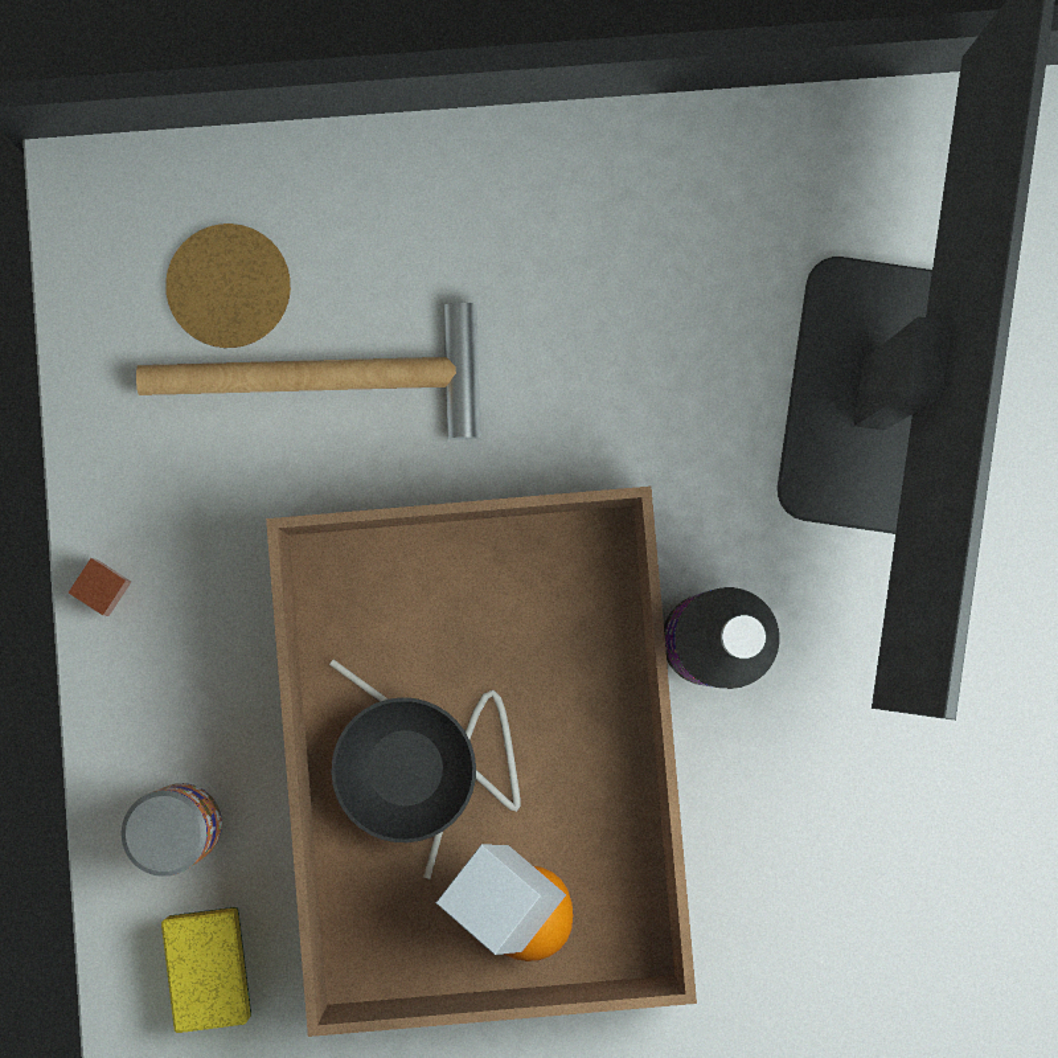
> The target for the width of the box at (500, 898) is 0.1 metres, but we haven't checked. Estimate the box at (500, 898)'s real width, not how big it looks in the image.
roughly 0.08 metres
